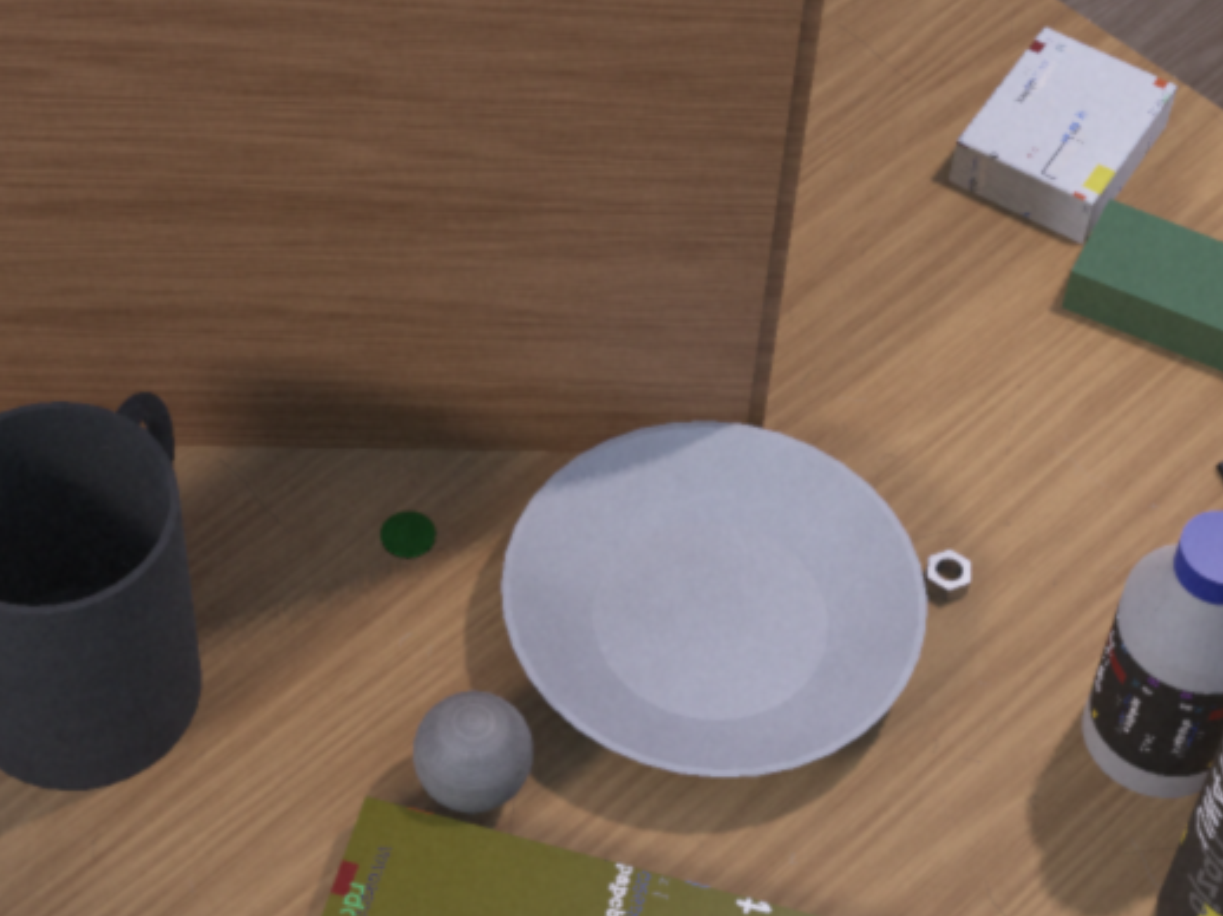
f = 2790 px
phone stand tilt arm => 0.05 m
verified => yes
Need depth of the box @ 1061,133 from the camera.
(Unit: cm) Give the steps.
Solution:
Real span ~ 6.8 cm
Endpoints: (990, 98), (1135, 167)
Span in pixels = sqrt((1135 - 990)**2 + (167 - 98)**2) = 161 px
Depth = focal length * real span / span in pixels = 2790 * 6.8 / 161 = 117.8 cm
